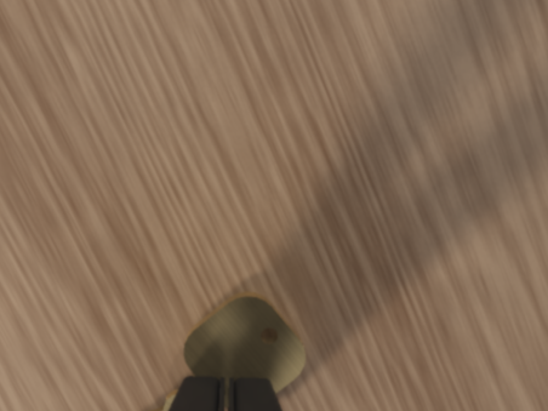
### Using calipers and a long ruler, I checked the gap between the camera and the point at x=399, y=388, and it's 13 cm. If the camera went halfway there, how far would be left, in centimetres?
That would be 6.5 cm.

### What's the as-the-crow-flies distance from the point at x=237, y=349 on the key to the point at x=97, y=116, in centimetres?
It comes to 5.3 cm.

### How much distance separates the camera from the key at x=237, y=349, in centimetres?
Depth: 12.3 cm.

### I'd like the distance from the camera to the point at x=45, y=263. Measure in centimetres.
The depth is 12.1 cm.

